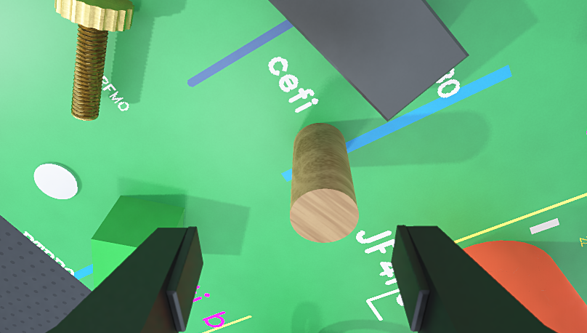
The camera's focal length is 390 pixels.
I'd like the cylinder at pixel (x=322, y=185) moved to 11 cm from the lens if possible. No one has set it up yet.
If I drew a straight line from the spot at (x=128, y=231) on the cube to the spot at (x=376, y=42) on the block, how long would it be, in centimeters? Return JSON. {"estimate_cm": 15.5}
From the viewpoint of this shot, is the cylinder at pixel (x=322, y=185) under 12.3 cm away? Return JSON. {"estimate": false}
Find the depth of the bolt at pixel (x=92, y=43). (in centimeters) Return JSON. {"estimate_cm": 16.3}
